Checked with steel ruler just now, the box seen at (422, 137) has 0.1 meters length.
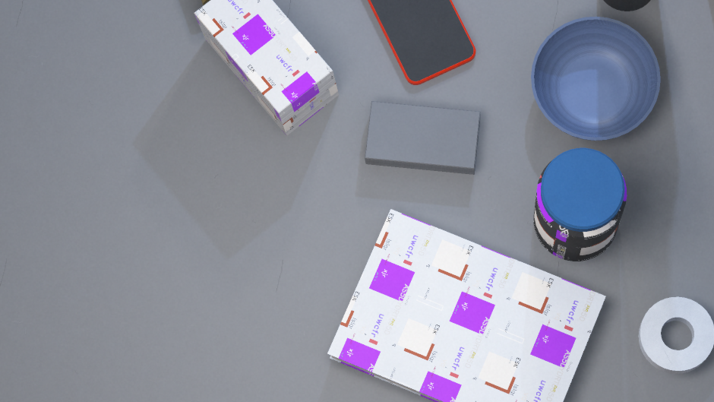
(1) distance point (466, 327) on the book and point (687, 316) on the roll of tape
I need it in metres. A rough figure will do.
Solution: 0.2 meters
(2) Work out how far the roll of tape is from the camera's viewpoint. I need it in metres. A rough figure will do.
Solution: 1.7 meters
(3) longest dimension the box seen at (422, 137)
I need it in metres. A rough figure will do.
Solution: 0.1 meters
